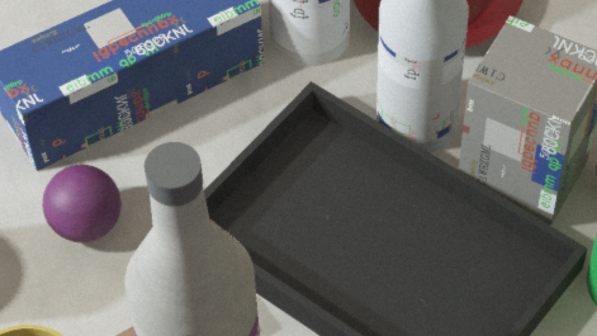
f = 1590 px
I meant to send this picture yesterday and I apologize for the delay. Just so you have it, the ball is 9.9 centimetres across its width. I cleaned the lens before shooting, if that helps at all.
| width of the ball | 9.9 centimetres |
